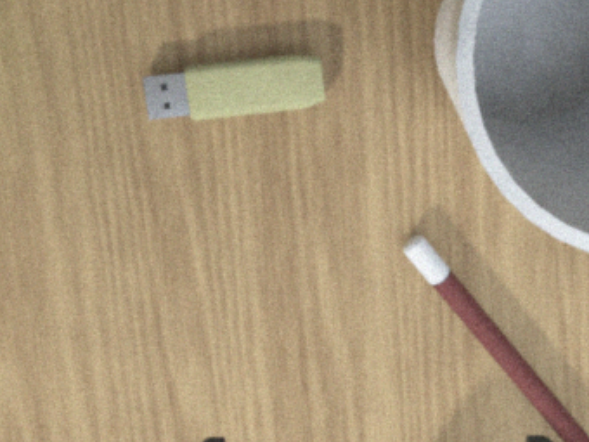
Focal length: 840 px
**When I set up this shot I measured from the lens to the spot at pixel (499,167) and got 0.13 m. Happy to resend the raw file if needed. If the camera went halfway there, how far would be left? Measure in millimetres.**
That would be 65 millimeters.

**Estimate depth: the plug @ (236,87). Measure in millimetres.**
The depth is 201 millimeters.

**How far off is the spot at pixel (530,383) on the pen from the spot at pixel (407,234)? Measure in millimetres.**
Straight line: 51 millimeters.

